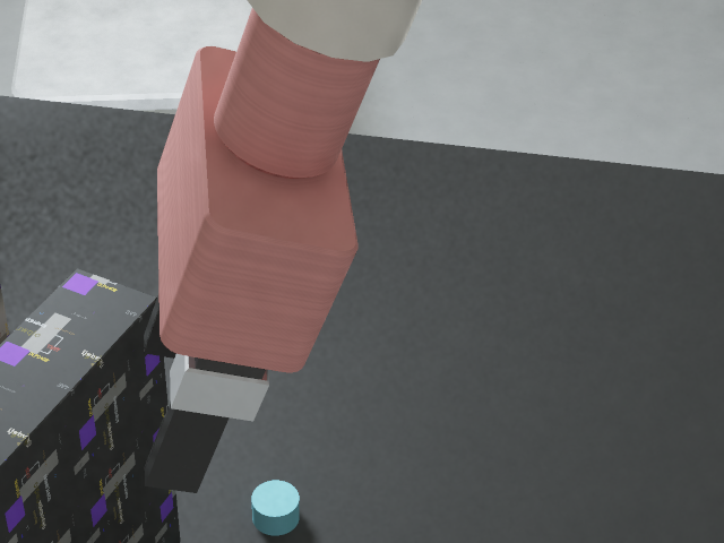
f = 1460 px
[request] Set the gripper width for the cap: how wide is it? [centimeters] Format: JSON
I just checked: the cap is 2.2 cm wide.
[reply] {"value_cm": 2.2}
